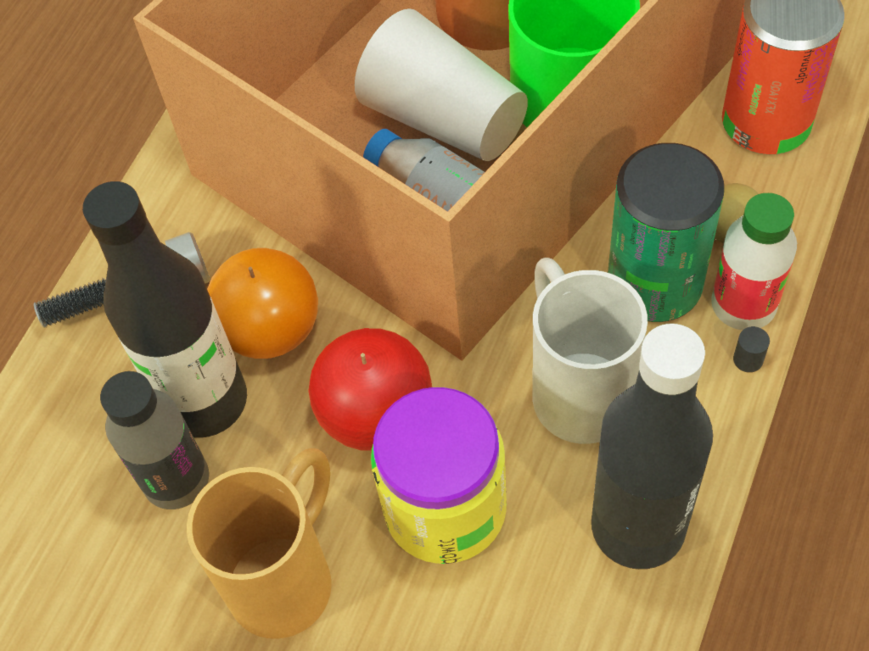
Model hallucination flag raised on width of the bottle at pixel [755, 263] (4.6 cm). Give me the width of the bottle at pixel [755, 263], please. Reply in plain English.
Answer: I'd put it at 4.3 cm.
